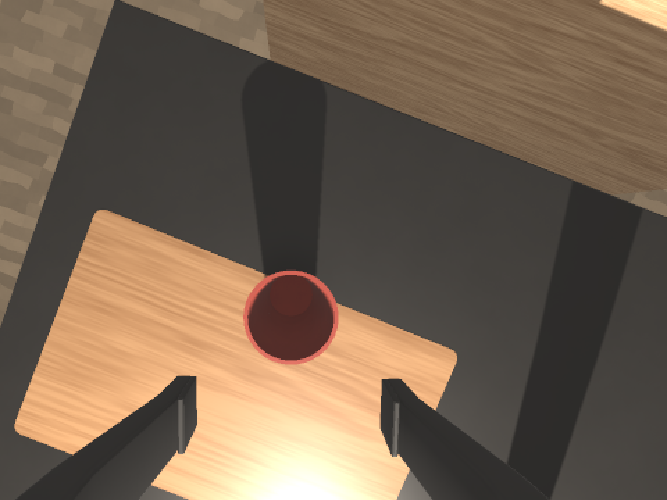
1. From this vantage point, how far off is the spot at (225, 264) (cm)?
34.9 cm
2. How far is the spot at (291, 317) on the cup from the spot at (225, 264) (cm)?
8 cm
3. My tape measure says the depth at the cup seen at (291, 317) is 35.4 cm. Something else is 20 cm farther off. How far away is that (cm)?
55.4 cm
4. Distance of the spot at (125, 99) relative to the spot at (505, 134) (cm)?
101.1 cm
